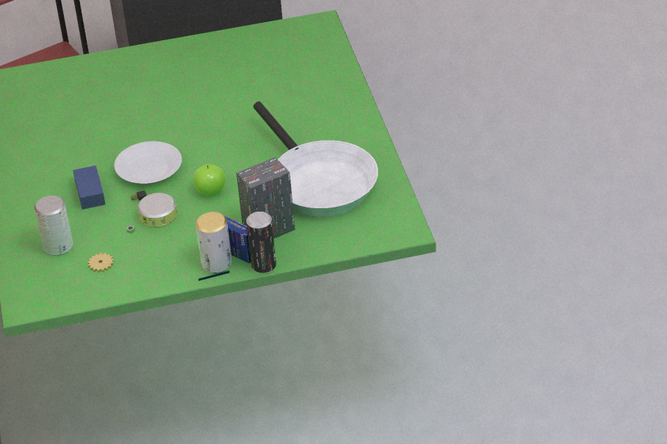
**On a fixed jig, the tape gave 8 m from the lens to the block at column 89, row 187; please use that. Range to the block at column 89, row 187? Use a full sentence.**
Relative to the camera, the block at column 89, row 187 sits at a depth of 8 m.

